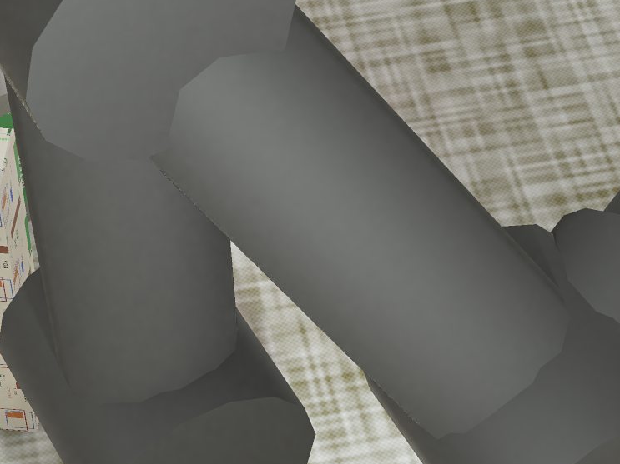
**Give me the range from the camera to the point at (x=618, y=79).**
1255 millimetres.

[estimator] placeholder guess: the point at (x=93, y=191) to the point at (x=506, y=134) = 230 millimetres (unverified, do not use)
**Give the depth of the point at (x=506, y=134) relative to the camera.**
1227 millimetres.

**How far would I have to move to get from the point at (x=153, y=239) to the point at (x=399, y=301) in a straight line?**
91 millimetres.

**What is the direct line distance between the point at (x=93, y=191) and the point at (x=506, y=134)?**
498 millimetres.

